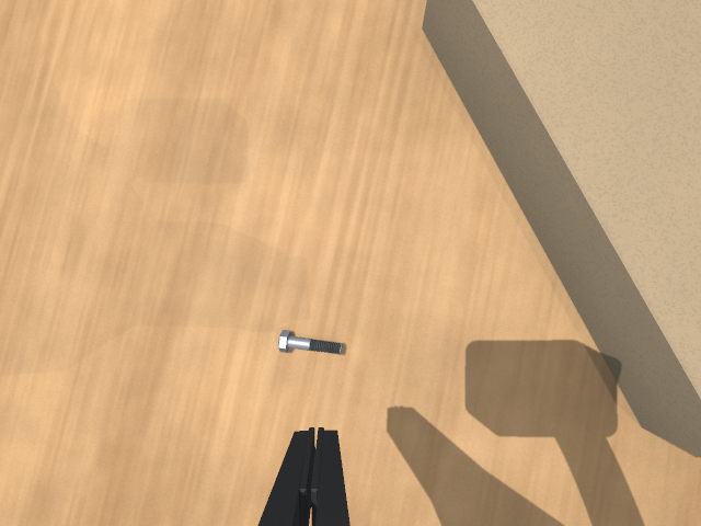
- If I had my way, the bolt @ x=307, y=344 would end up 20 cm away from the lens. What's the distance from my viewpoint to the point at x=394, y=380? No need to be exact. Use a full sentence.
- The distance from the camera to the point at x=394, y=380 is 18 cm.
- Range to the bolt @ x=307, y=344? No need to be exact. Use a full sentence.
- Along the camera's viewing axis, the bolt @ x=307, y=344 is 17 cm out.
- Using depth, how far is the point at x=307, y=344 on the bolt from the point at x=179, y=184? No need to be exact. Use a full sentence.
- The straight-line distance between the point at x=307, y=344 on the bolt and the point at x=179, y=184 is 11 cm.
